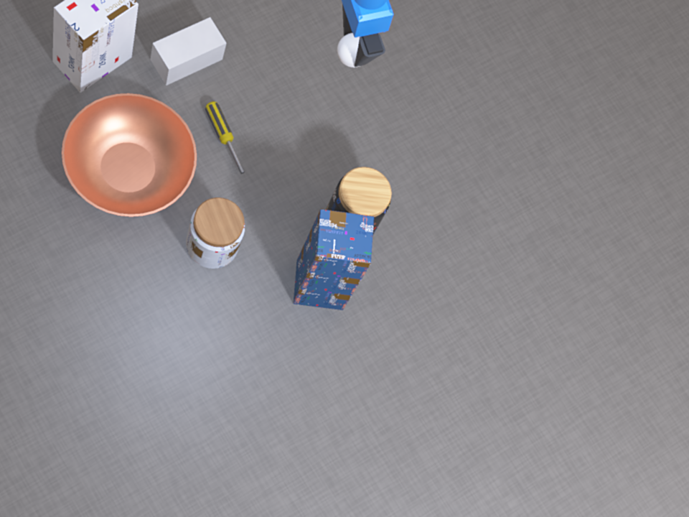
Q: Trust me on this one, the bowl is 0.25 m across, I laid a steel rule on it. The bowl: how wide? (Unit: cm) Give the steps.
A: Actual size = 25.0 cm (as stated)
Answer: 25.0 cm
